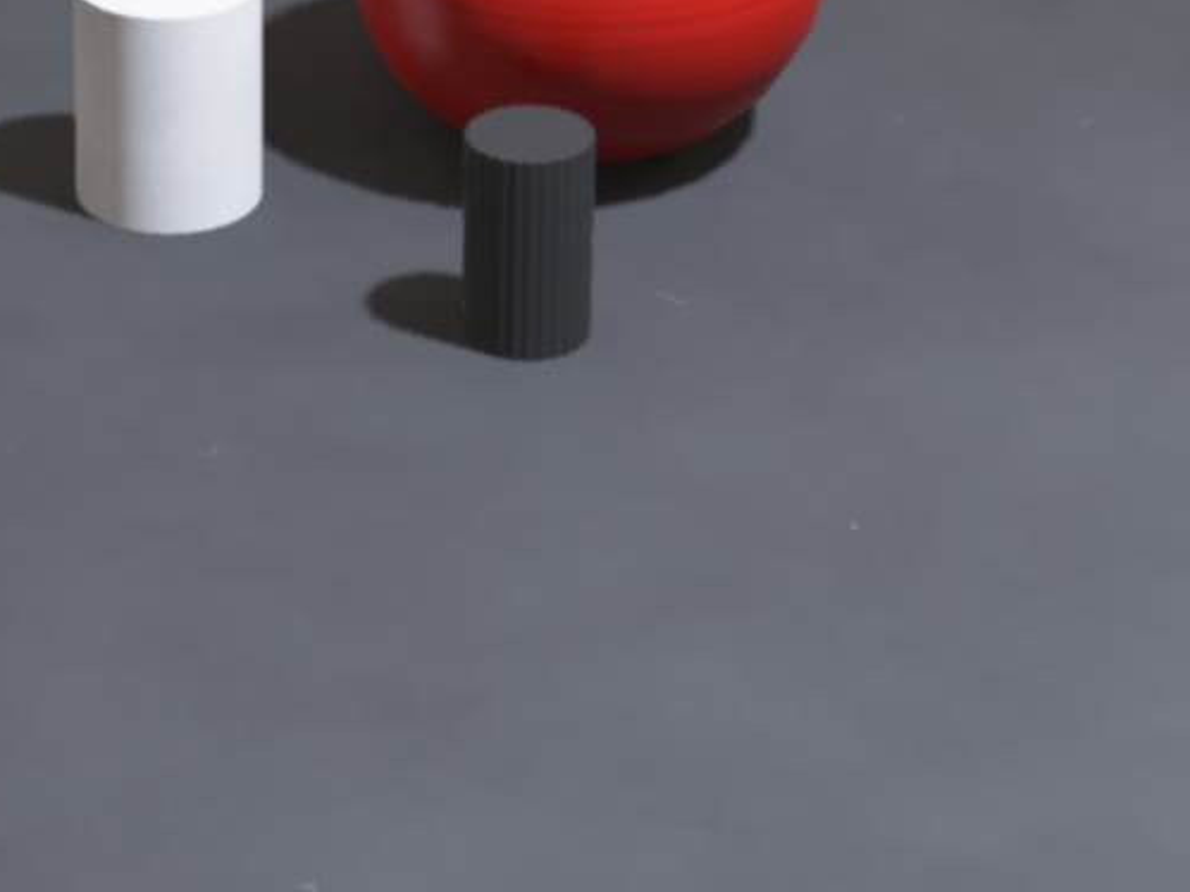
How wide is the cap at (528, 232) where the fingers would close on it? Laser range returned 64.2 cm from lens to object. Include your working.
Depth ≈ 64.2 cm (from the question)
Edge pixels: (464, 231), (593, 235)
Span in the image = √((593 - 464)² + (235 - 231)²) = 129 px
Focal length ≈ 6450 px
Real span = depth × span in the image / focal length = 64.2 × 129 / 6450 = 1.3 cm
